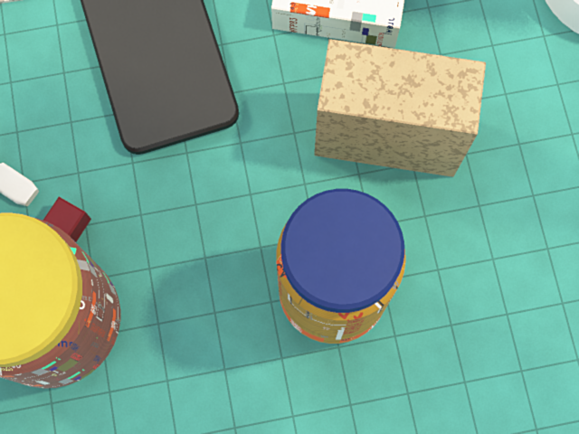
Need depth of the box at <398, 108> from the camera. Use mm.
Relative to the camera, the box at <398, 108> sits at a depth of 488 millimeters.
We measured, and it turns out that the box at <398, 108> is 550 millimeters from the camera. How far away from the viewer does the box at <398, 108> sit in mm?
Seen from the camera, the box at <398, 108> lies at a depth of 550 millimeters.
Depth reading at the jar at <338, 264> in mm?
The camera sees the jar at <338, 264> at a depth of 482 millimeters.
